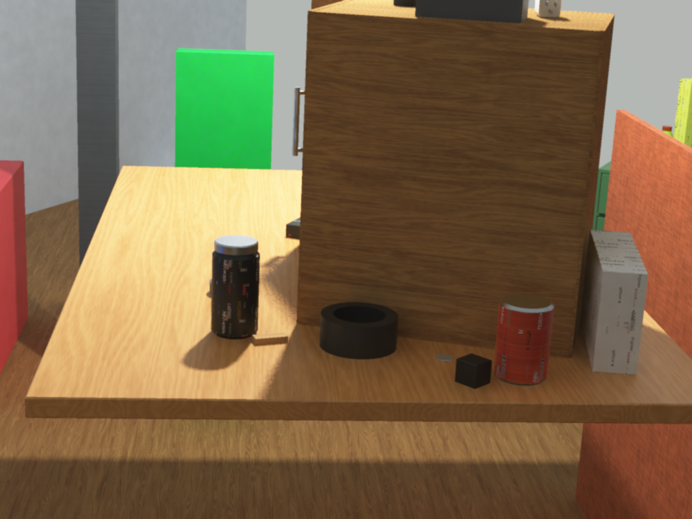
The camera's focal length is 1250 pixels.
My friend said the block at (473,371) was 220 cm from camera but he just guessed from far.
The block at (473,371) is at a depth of 168 cm.
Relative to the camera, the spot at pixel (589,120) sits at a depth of 172 cm.
